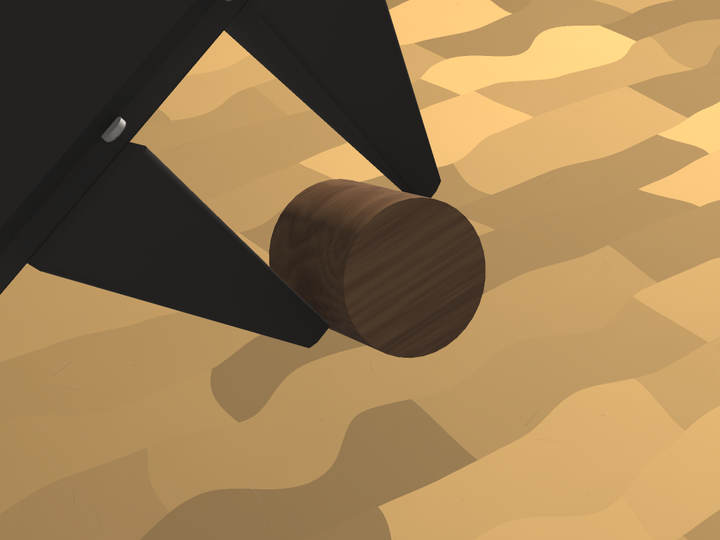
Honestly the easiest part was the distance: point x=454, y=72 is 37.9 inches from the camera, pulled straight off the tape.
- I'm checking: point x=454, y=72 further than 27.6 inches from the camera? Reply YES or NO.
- YES
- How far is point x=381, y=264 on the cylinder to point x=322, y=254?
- ~0.4 inches
